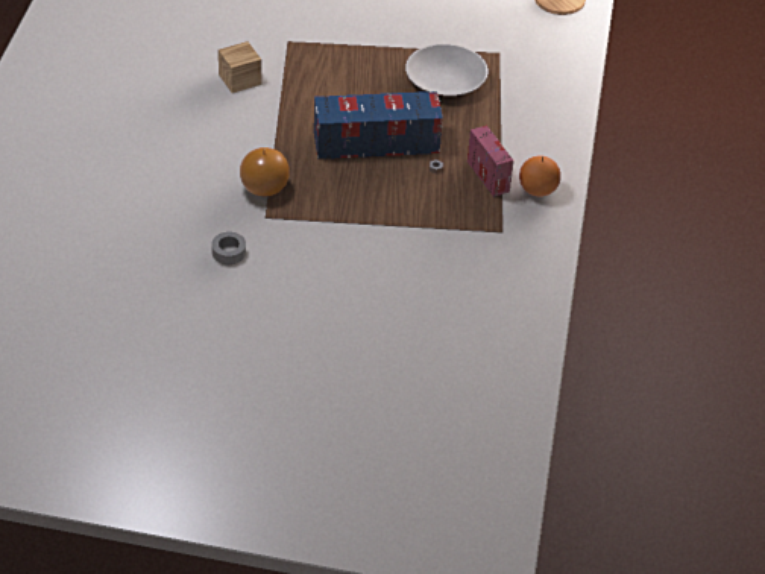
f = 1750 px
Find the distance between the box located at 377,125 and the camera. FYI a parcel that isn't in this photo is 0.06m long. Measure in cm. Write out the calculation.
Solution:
Real size ~ 20.2 cm
Edge pixels: (314, 127), (441, 122)
Size in the image = sqrt((441 - 314)**2 + (127 - 122)**2) = 127 px
Distance from the camera = focal length * real size / size in the image = 1750 * 20.2 / 127 = 278.3 cm
